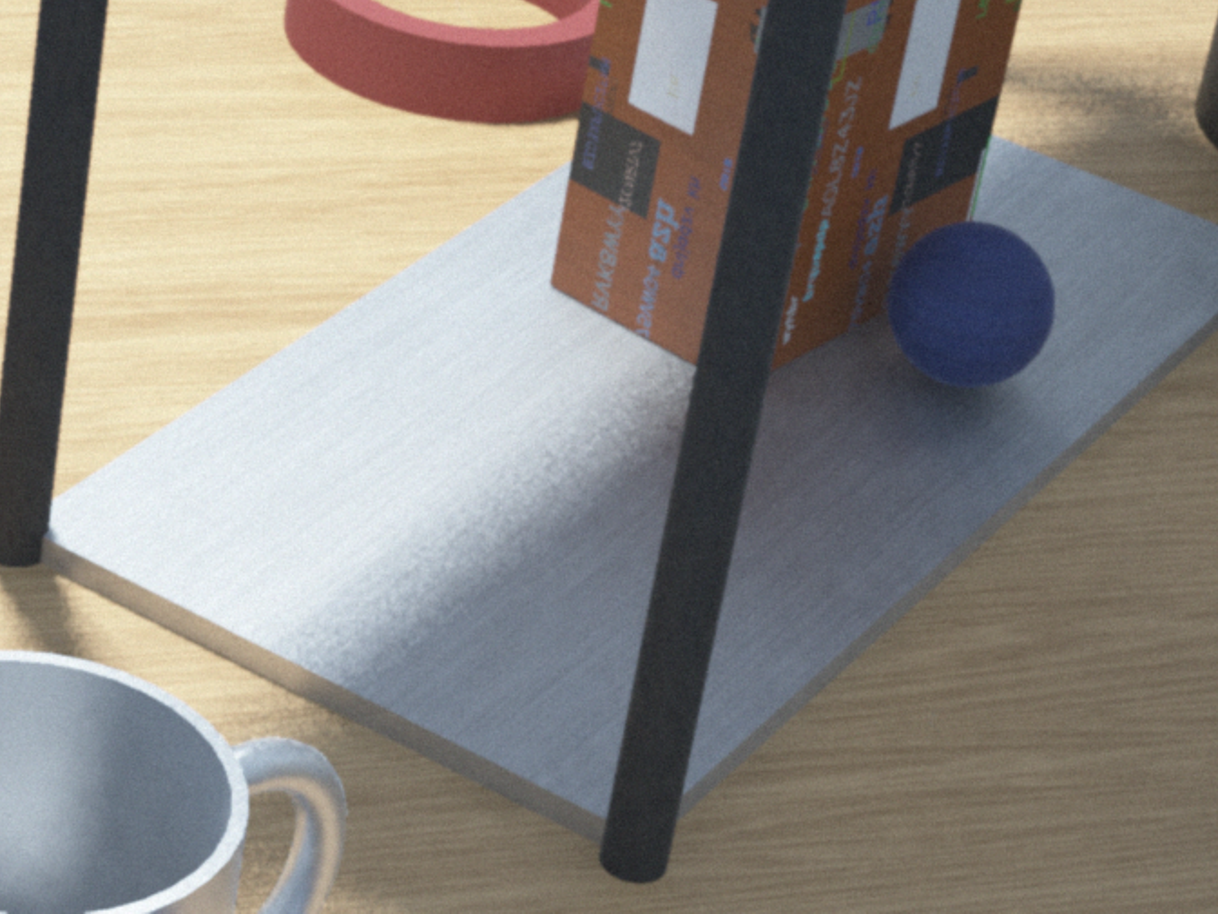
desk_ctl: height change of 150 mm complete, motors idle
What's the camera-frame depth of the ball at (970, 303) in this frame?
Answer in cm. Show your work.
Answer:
True size ≈ 4.0 cm
Opposite edges: (889, 304), (1053, 304)
Size in pixels = 1053 - 889 = 164 px
Focal length ≈ 4350 px
Depth = focal length · true size / size in pixels = 4350 · 4.0 / 164 = 106.1 cm
